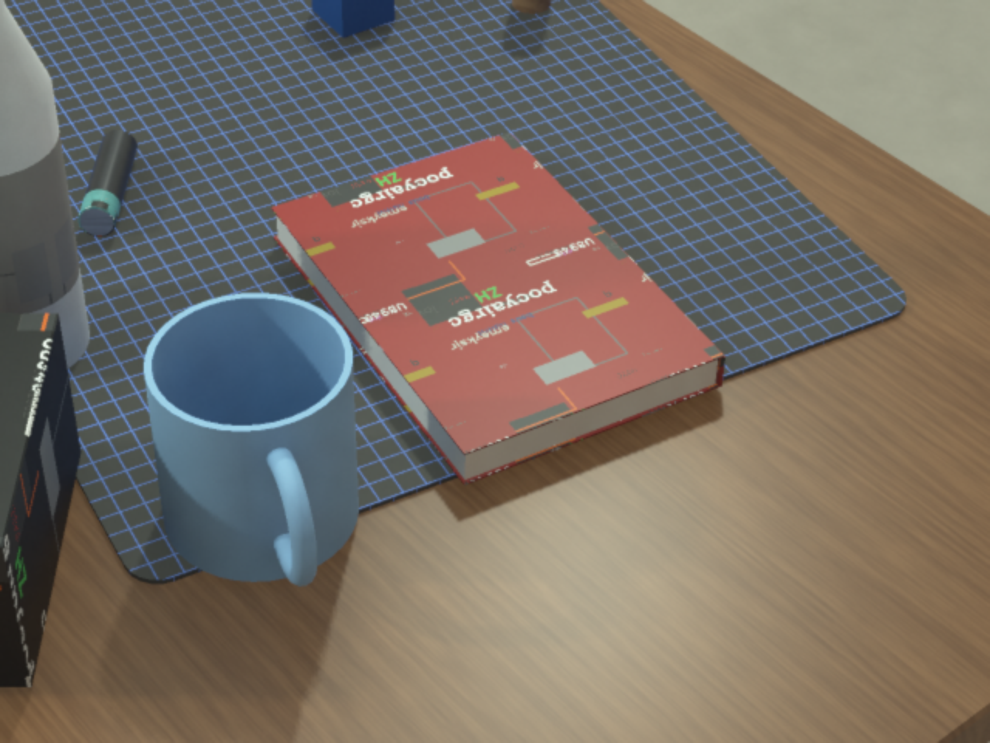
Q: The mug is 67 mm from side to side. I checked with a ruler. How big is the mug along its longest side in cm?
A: approximately 9.8 centimetres
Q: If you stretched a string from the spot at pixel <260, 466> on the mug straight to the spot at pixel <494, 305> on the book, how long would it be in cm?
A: approximately 15.5 centimetres
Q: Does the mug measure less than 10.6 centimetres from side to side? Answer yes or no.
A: yes
